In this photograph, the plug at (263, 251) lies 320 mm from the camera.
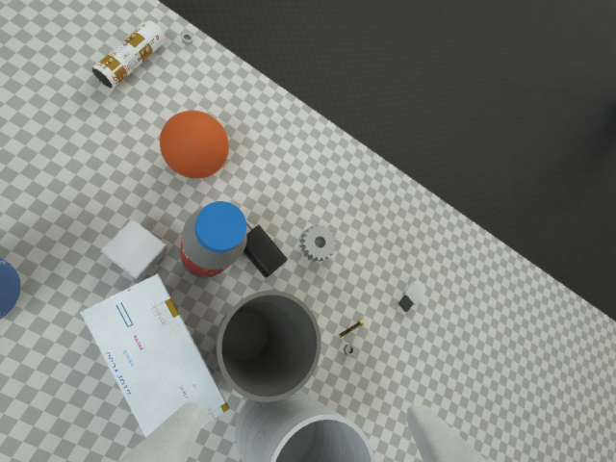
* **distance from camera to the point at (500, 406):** 392 mm
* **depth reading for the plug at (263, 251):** 320 mm
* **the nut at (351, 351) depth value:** 343 mm
